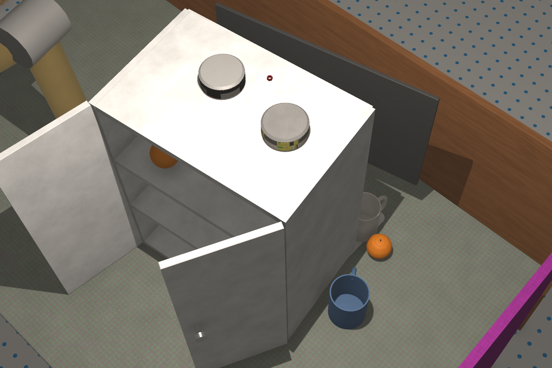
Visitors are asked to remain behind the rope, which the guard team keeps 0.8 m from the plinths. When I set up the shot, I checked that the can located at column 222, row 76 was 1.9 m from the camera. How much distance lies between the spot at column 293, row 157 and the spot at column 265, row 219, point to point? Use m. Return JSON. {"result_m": 0.3}
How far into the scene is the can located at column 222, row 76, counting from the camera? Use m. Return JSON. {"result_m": 1.9}
